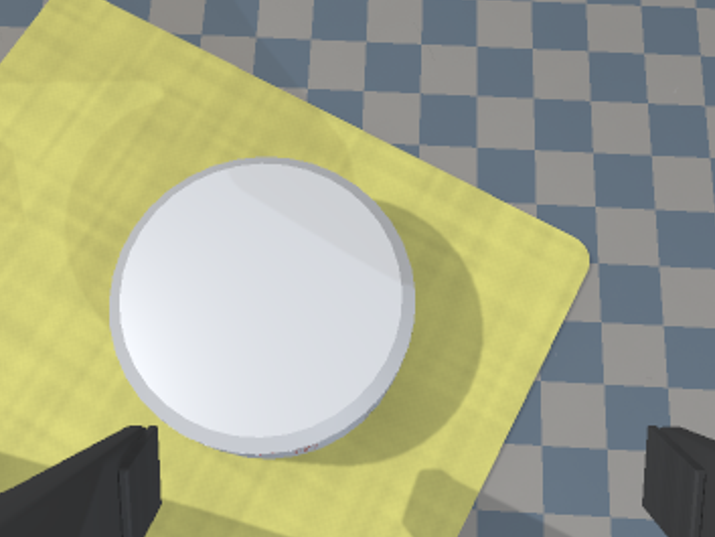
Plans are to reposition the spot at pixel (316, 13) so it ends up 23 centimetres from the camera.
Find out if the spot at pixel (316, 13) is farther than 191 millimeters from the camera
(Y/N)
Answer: Y
